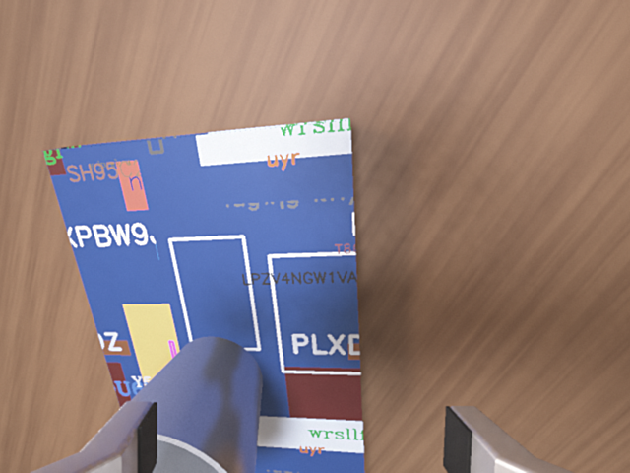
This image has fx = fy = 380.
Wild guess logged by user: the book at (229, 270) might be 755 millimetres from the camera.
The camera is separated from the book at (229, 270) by 208 millimetres.
